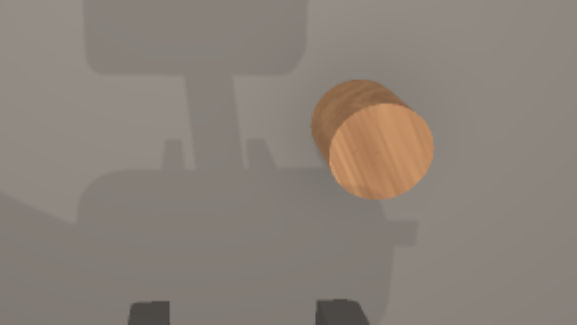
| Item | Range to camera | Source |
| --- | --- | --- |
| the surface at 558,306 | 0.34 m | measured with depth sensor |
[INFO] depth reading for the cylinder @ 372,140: 0.25 m
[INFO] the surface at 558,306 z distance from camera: 0.34 m
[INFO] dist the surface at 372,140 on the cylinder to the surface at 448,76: 0.06 m
